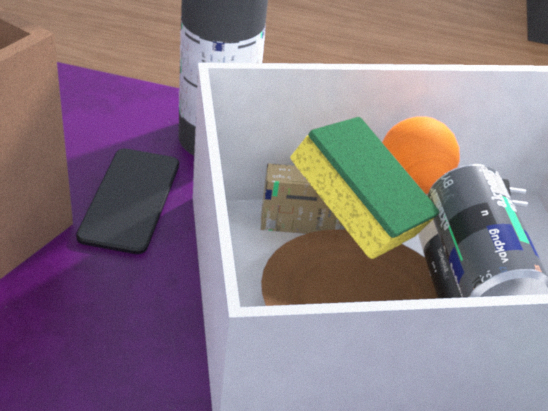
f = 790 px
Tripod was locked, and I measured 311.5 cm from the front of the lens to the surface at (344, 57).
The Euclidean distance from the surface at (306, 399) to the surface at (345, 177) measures 23.1 cm.
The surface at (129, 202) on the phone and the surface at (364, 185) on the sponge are 40.2 cm apart.
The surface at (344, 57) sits 311.5 cm from the camera.
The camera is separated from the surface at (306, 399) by 80.1 cm.
